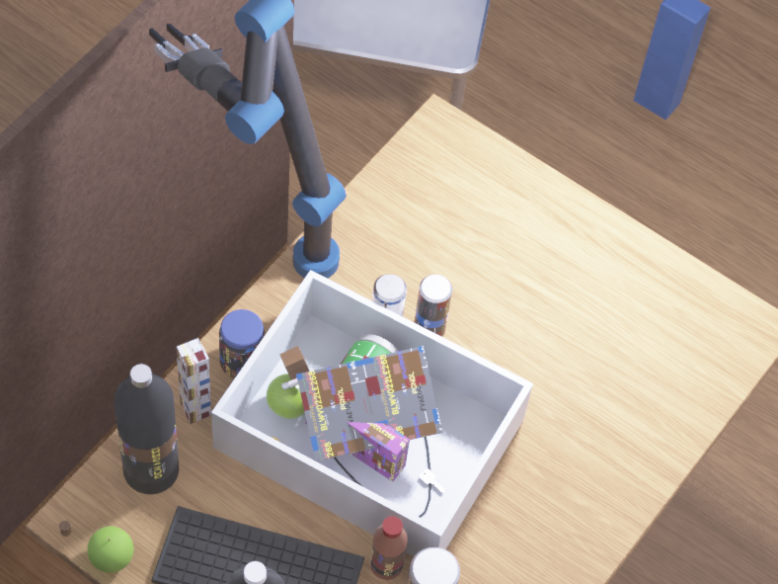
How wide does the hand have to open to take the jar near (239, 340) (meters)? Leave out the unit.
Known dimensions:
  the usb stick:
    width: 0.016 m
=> 0.06
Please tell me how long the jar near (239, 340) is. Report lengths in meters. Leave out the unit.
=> 0.1
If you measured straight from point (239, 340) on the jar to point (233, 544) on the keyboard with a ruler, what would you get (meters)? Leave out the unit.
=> 0.32
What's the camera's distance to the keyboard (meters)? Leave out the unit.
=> 2.92
